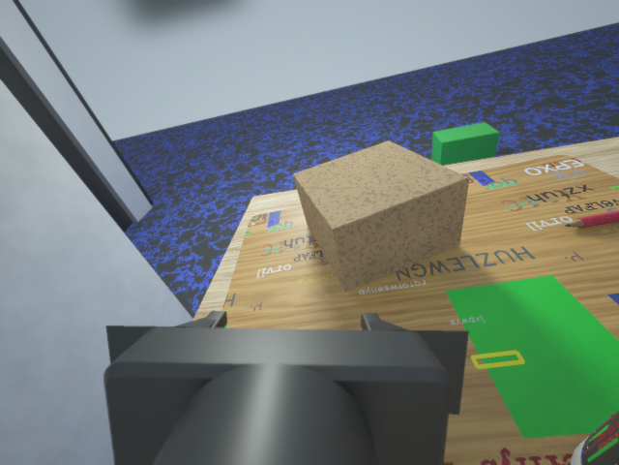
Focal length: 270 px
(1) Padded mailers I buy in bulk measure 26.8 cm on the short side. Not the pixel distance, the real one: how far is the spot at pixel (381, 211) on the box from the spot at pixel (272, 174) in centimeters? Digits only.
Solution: 193.7
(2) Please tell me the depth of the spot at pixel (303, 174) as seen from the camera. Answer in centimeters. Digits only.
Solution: 30.8
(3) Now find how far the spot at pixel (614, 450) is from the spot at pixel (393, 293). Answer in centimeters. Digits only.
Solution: 15.1
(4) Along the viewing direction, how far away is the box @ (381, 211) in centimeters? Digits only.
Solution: 21.9
